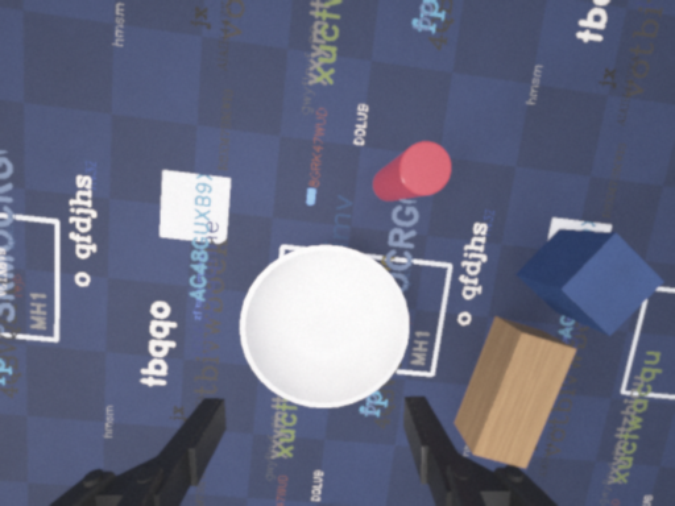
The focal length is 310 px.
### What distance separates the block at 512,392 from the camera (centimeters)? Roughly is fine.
About 22cm.

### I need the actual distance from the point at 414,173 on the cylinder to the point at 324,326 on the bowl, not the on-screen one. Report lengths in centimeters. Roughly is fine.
About 14cm.

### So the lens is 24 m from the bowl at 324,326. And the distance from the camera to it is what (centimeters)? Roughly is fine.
I think there's been a mix-up: it looks like 24cm, not 24 m.

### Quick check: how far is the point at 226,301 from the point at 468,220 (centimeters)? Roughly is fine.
About 20cm.

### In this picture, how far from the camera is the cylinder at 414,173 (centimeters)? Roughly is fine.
About 15cm.

